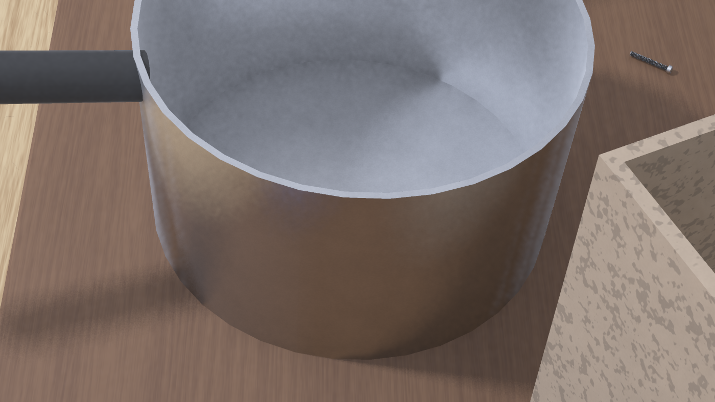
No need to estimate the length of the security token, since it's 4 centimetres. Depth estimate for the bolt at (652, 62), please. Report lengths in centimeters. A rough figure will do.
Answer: 75 centimetres
